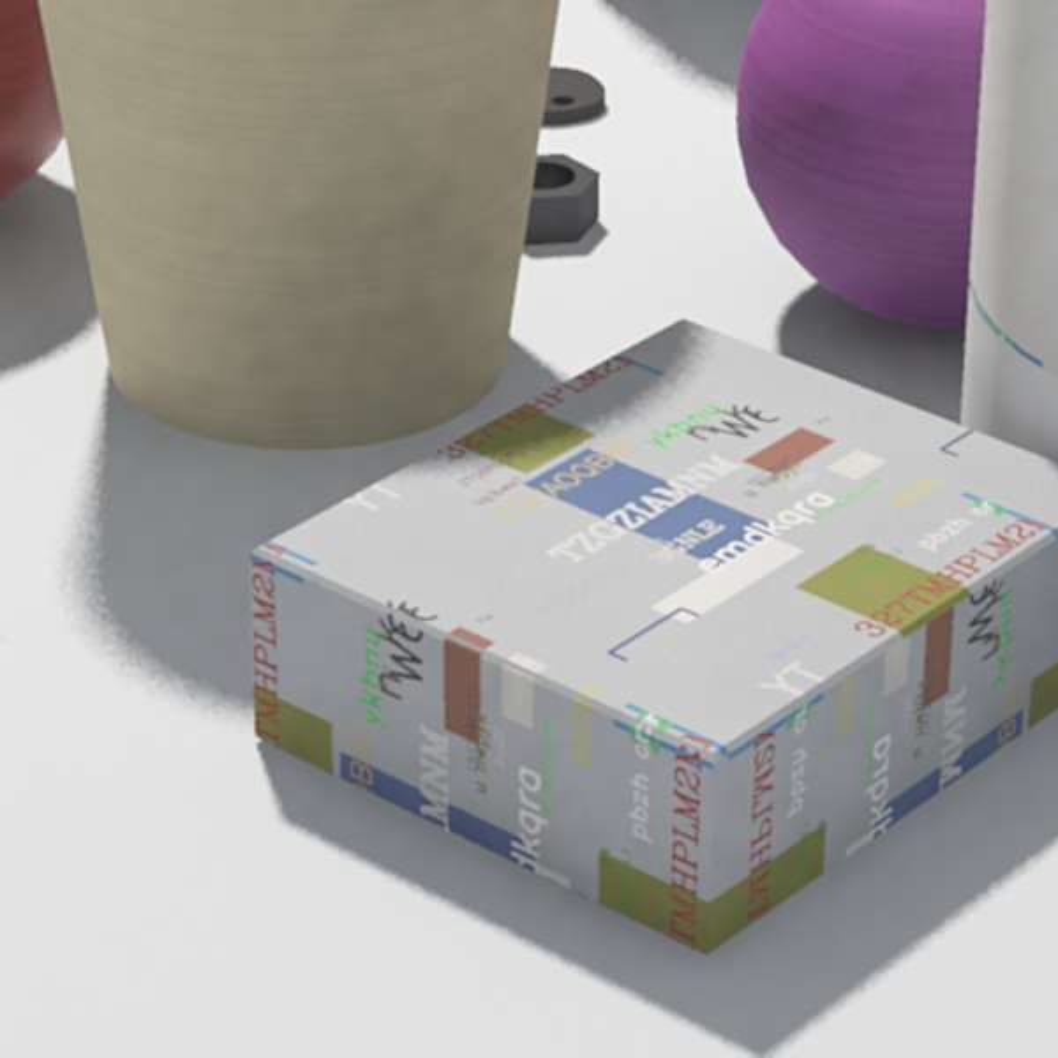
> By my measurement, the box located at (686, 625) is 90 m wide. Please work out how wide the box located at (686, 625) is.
Roughly 90 mm. The 90 m figure must have the wrong number or unit.
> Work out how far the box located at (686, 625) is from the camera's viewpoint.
544 mm
